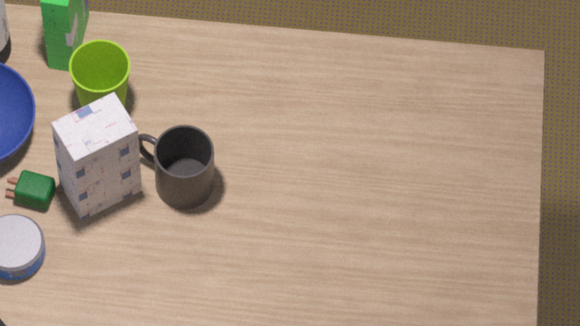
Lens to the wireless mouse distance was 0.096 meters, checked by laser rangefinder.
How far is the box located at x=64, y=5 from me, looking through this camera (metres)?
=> 2.8 meters
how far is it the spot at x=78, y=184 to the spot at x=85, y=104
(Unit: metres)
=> 0.16 meters
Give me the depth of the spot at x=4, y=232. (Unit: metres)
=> 2.8 meters
